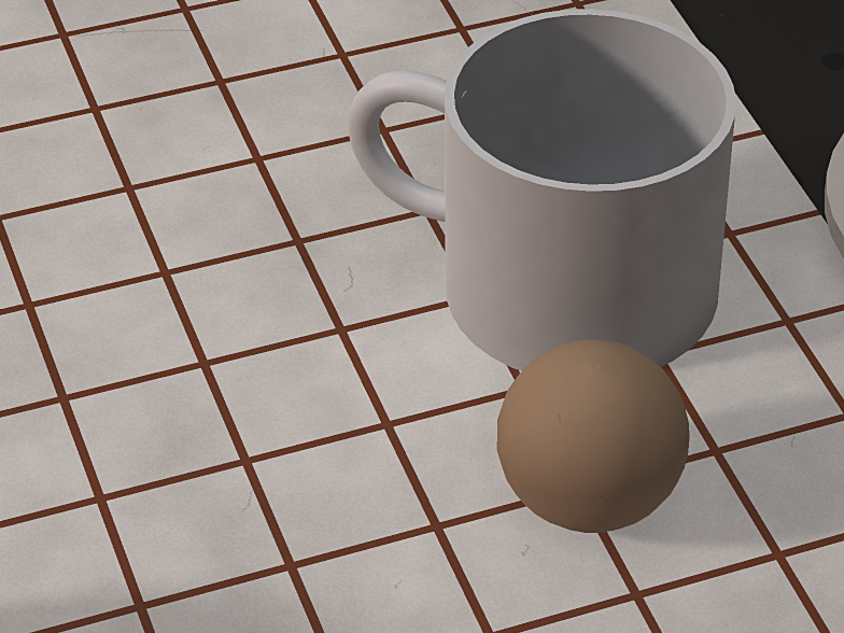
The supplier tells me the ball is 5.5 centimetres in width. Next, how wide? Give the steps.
Actual size ≈ 5.5 cm (your figure)
There's nothing to calculate: the width is 5.5 cm.
